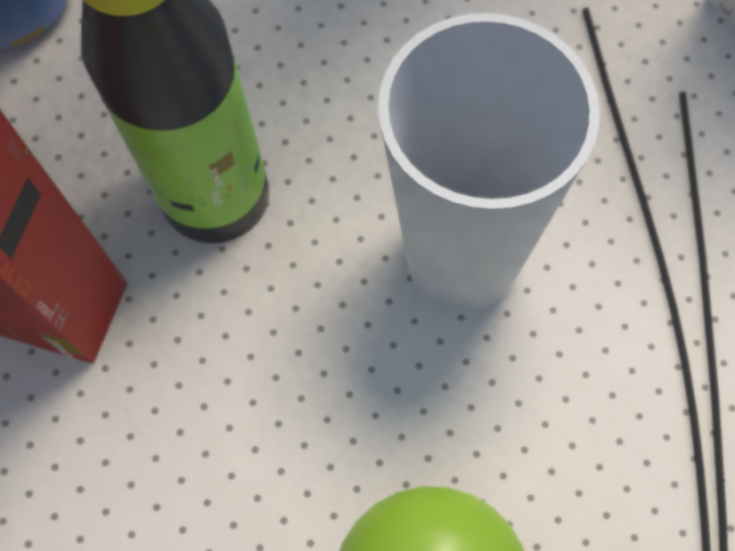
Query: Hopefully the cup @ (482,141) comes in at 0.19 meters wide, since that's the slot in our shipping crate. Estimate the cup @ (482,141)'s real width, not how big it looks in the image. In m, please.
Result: 0.064 meters
